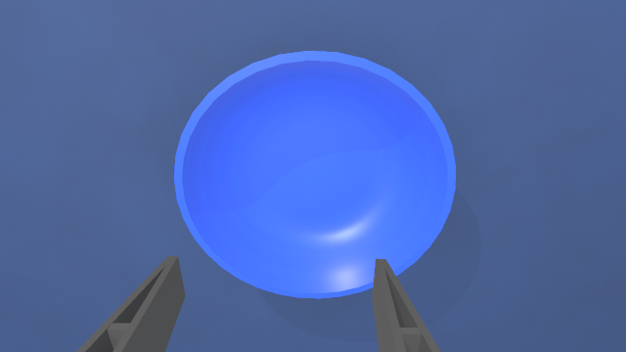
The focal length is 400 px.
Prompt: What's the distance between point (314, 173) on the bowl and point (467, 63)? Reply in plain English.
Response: Taking depth into account, point (314, 173) on the bowl and point (467, 63) are 7.3 cm apart.

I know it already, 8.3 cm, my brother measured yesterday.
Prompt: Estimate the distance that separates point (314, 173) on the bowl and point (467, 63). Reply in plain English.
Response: The straight-line distance between point (314, 173) on the bowl and point (467, 63) is 8.3 cm.

